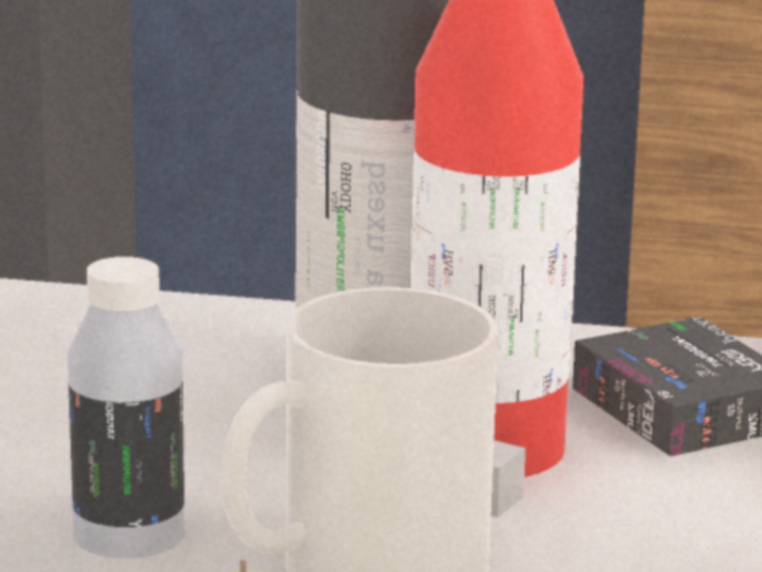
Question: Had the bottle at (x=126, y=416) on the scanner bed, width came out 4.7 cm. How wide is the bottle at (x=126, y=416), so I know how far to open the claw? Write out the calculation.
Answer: True size ≈ 4.7 cm (as stated)
Answer: 4.7 cm
